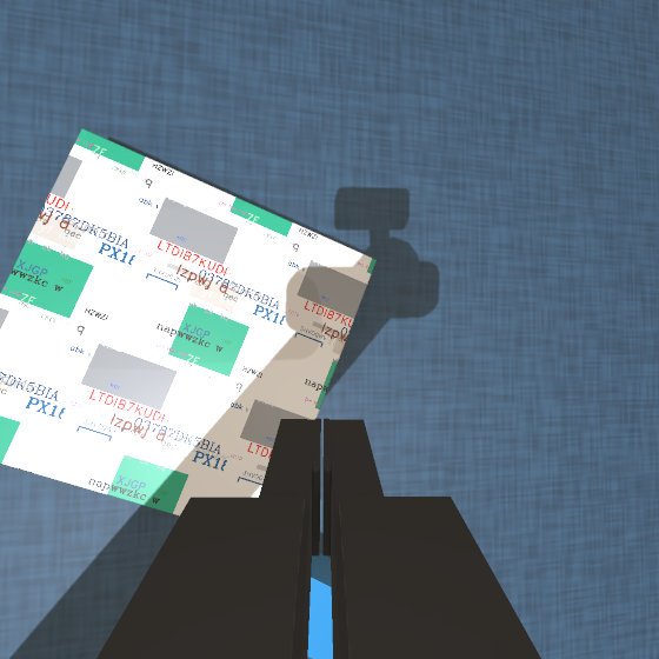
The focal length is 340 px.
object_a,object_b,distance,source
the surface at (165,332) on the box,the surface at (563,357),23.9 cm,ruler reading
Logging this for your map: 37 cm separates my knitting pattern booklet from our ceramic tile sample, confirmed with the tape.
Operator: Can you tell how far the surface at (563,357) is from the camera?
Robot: ~22.1 cm.
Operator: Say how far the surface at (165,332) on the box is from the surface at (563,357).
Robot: 23.9 cm.
